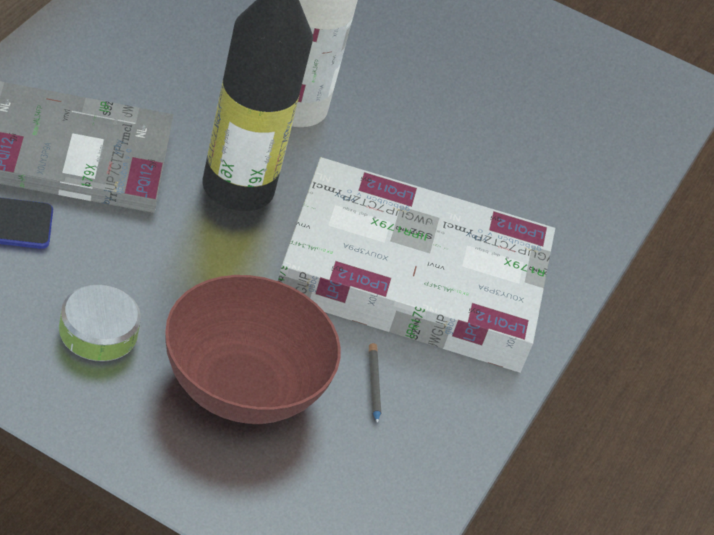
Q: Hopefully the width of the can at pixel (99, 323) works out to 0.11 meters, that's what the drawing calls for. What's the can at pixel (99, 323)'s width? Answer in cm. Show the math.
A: Distance ≈ 182.4 cm
Edge pixels: (60, 315), (138, 330)
Size in the image = √((138 - 60)² + (330 - 315)²) = 79 px
Focal length ≈ 1730 px
Actual size = distance × size in the image / focal length = 182.4 × 79 / 1730 = 8.3 cm
